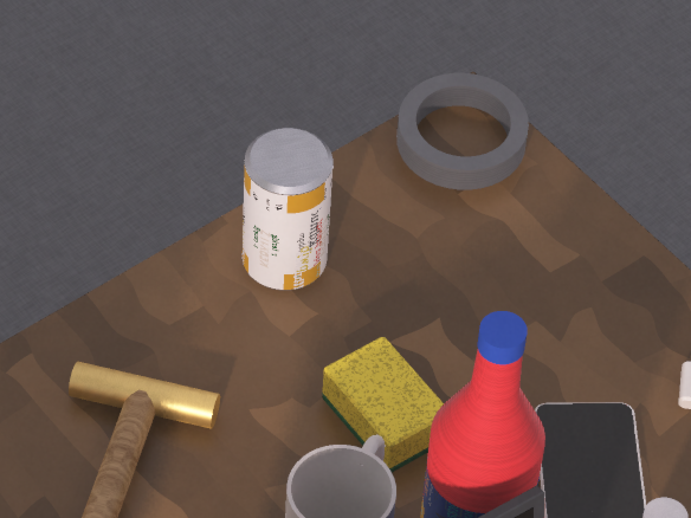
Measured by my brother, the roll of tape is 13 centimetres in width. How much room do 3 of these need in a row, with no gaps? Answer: That comes to 39 centimetres.
